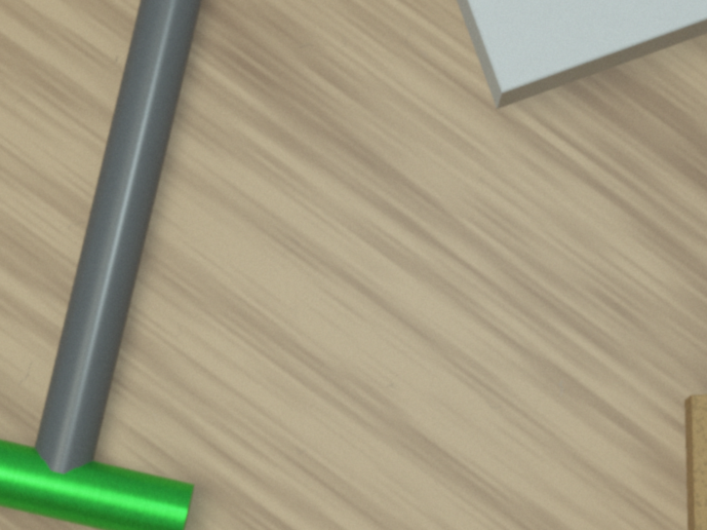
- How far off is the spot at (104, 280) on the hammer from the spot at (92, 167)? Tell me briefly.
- Roughly 0.06 m in a straight line.
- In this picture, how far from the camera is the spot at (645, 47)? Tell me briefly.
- Maybe 2.04 m.
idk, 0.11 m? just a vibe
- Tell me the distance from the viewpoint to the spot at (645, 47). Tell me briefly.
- 2.04 m or so.
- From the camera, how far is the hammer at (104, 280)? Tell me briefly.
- It's about 2.04 m away.
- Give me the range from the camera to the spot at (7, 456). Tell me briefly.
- Looks like 2.03 m.
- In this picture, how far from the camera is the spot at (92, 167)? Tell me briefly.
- It's roughly 2.07 m from the lens.
